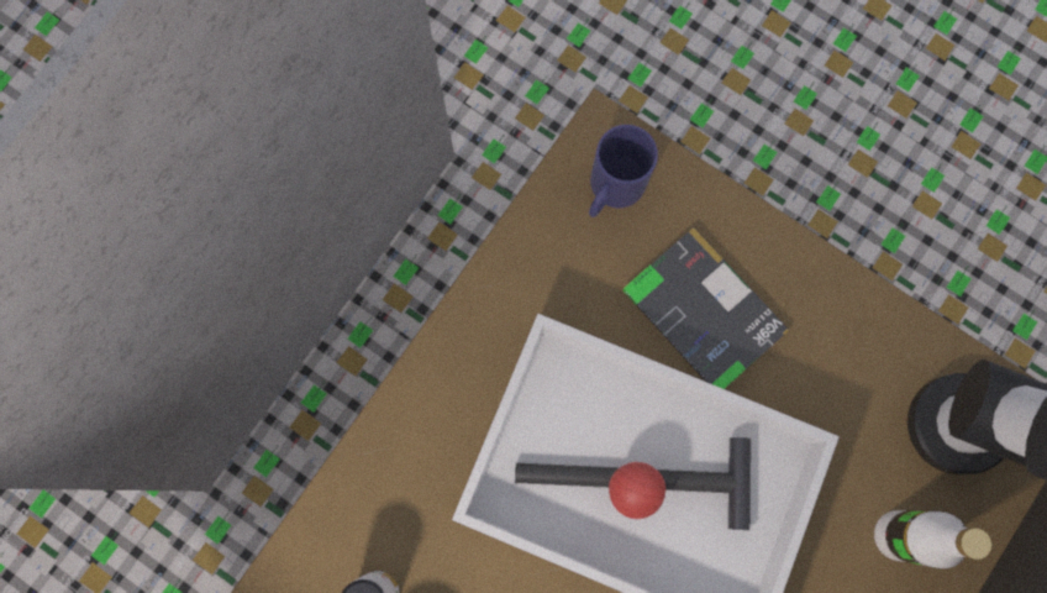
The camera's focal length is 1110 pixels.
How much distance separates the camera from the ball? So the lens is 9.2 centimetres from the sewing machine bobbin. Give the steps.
Actual size ≈ 6.4 cm
Endpoints: (609, 491), (664, 491)
Apparent size = 664 − 609 = 55 px
Distance from the camera = focal length × actual size / apparent size = 1110 × 6.4 / 55 = 129.2 cm
